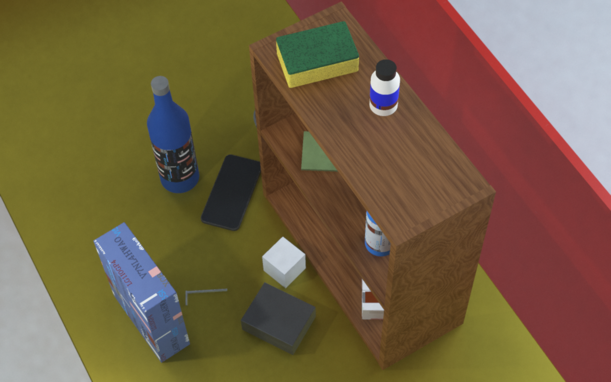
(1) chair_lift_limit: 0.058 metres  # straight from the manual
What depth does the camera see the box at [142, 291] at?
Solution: The box at [142, 291] has a depth from the camera of 1.79 metres.
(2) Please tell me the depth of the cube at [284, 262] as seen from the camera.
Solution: Along the camera's viewing axis, the cube at [284, 262] is 1.99 metres out.
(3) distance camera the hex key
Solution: The distance between the lens and the hex key is 2.01 metres.
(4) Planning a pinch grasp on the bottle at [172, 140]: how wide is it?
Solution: Width-wise, the bottle at [172, 140] comes in at 0.07 metres.
